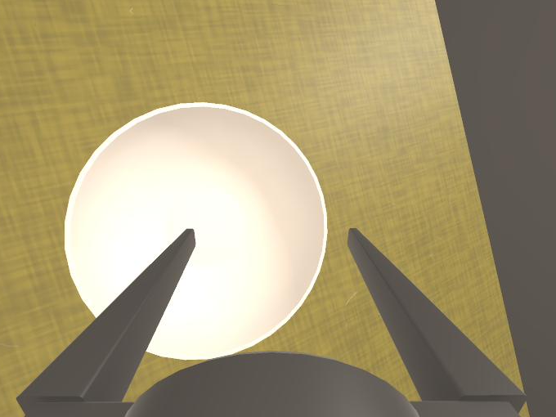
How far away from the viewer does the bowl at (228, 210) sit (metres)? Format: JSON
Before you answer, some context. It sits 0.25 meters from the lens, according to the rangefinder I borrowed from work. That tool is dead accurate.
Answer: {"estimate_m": 0.25}
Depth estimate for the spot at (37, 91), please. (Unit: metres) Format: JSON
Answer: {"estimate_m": 0.201}
